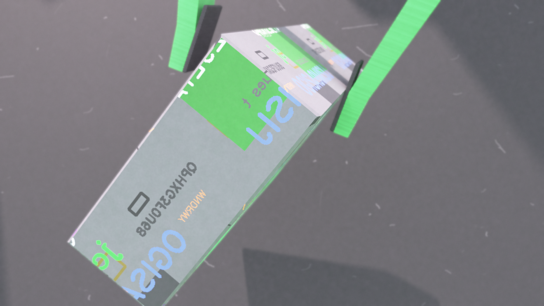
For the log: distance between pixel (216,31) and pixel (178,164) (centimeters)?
I get 25.2cm.
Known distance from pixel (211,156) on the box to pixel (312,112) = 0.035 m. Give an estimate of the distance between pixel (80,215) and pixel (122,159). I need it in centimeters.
I get 4.2cm.
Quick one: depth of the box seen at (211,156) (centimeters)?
The camera is 21.9cm from the box seen at (211,156).
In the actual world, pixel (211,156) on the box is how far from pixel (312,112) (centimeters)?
No need to estimate: it's 3.5cm.
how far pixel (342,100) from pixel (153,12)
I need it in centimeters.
I get 22.1cm.
